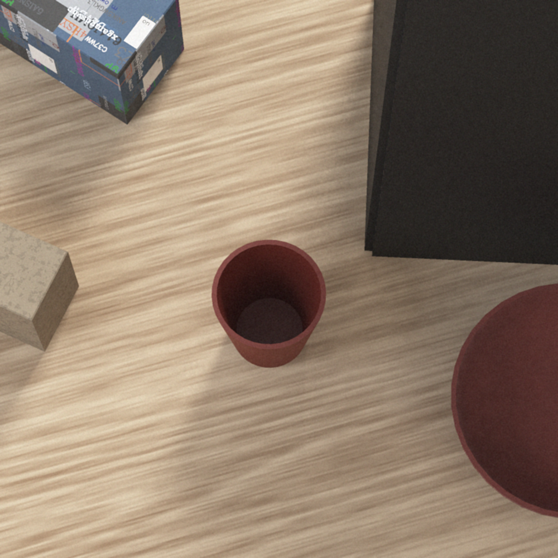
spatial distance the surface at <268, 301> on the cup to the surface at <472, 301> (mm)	128
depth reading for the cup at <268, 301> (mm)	1241
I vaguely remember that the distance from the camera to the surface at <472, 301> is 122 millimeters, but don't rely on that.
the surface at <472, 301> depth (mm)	1245
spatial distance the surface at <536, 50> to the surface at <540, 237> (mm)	274
